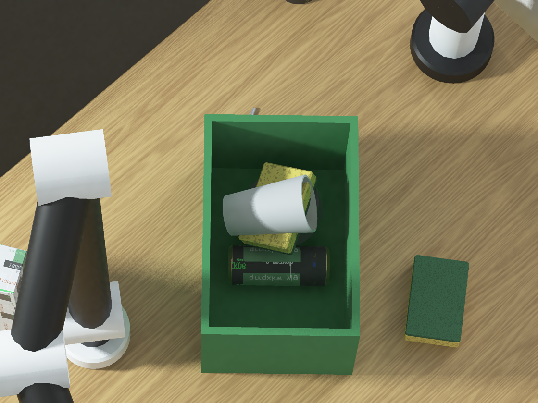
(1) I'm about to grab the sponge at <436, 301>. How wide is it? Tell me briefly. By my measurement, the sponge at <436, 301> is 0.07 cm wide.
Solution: Roughly 0.07 m. The 0.07 cm figure must have the wrong number or unit.
